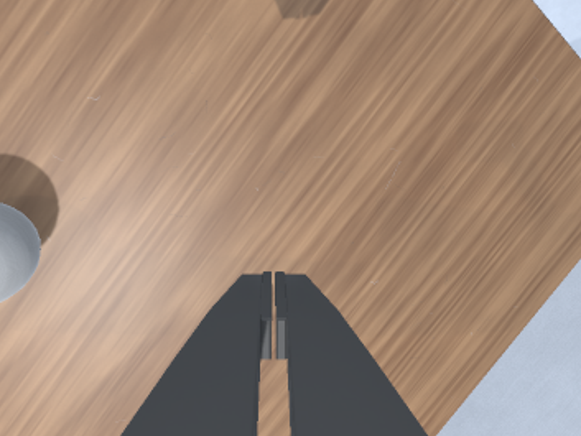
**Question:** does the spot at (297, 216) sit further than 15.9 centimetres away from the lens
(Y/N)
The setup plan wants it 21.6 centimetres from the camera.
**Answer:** Y.

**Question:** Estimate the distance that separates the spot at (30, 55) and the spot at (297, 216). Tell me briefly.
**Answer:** About 16.2 centimetres, straight-line.

